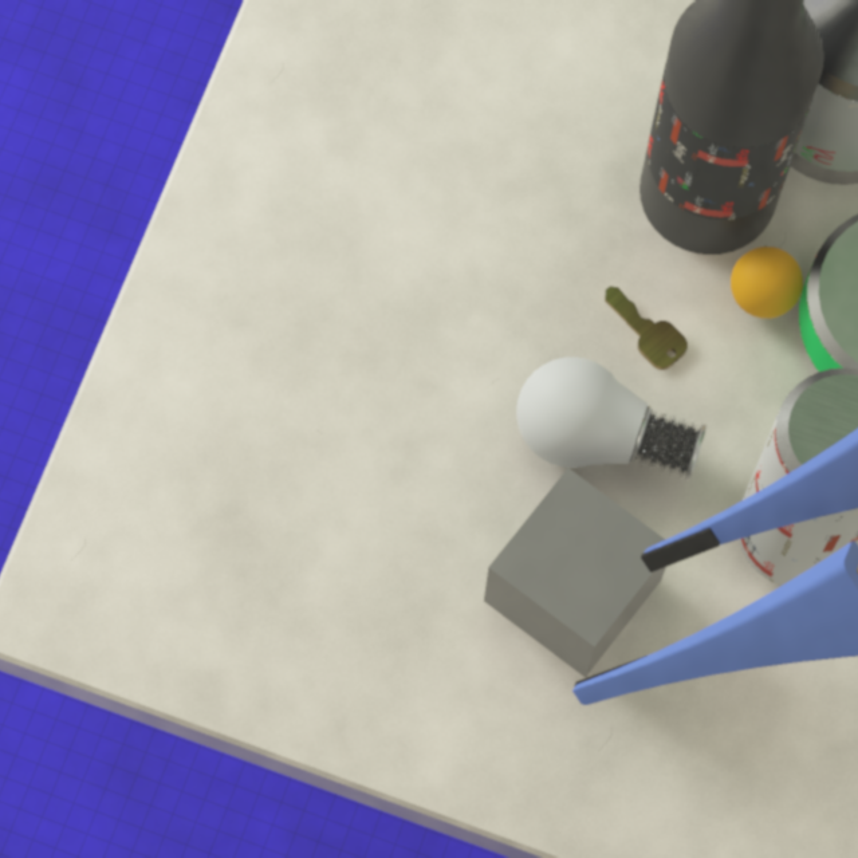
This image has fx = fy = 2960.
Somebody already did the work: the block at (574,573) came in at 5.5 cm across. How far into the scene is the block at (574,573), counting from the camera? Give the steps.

Actual size = 5.5 cm (given)
Opposite edges: (519, 528), (633, 615)
Size in the image = sqrt((633 - 519)**2 + (615 - 528)**2) = 143 px
Distance from the camera = focal length * actual size / size in the image = 2960 * 5.5 / 143 = 113.8 cm
